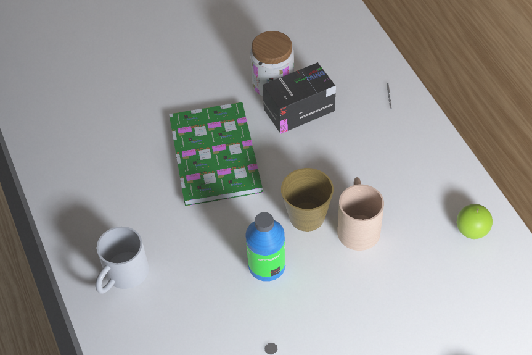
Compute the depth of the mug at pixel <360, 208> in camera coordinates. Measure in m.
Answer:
Approx. 1.61 m
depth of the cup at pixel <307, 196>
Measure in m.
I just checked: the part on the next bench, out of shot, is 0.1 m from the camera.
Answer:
Approx. 1.63 m
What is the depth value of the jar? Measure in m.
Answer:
Approx. 1.69 m
